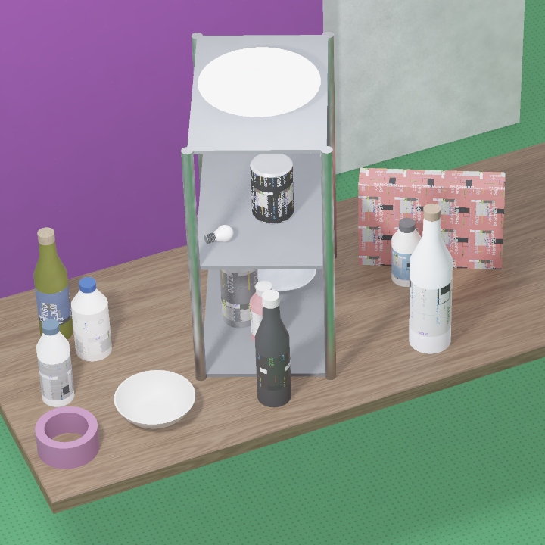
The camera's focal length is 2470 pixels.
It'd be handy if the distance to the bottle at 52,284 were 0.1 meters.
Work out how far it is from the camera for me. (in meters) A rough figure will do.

4.4

